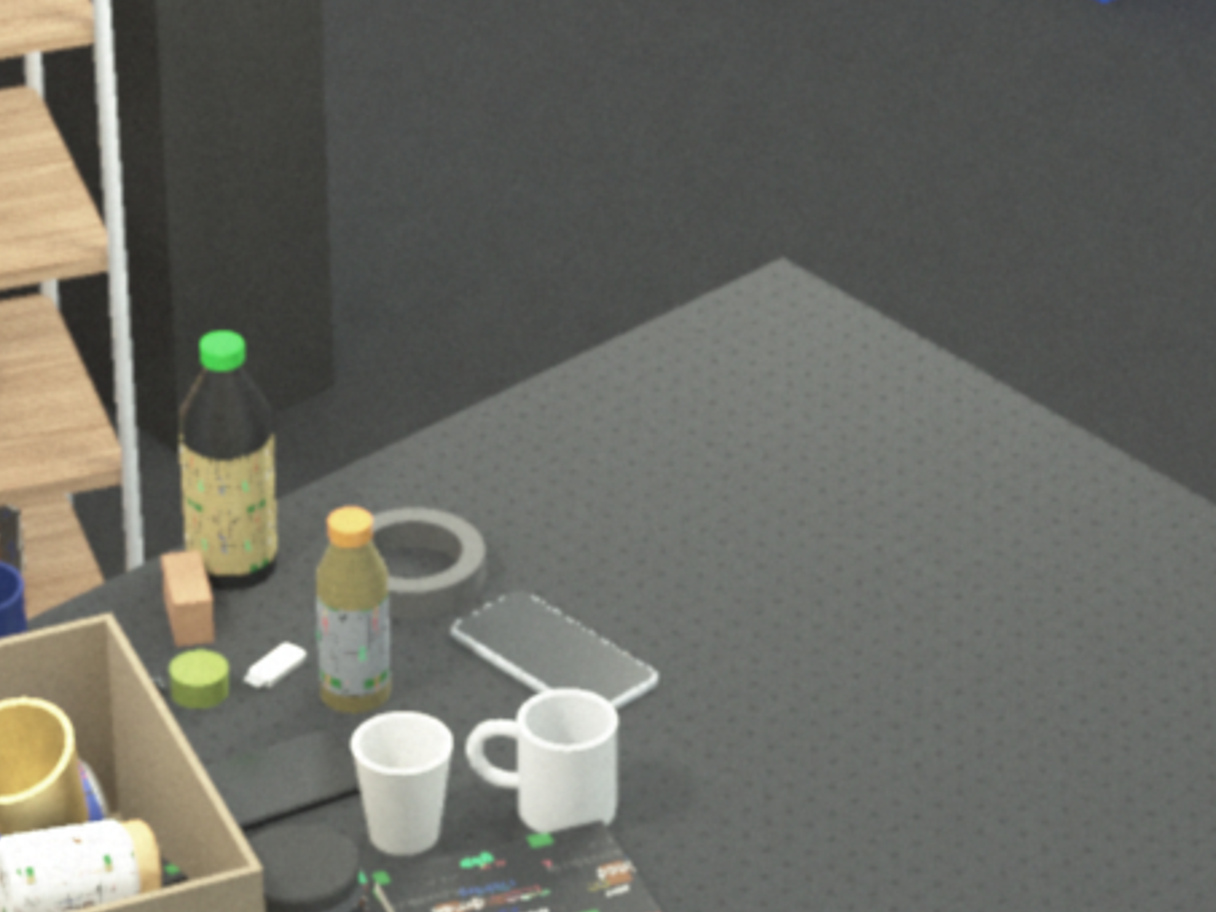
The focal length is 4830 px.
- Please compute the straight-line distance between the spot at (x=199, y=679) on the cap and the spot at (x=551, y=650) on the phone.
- 26 cm
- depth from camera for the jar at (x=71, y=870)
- 305 cm
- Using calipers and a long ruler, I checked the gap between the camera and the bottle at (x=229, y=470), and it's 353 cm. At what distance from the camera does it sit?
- 353 cm
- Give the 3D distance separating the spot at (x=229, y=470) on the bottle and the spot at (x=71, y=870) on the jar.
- 55 cm
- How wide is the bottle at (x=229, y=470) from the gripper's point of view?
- 6 cm
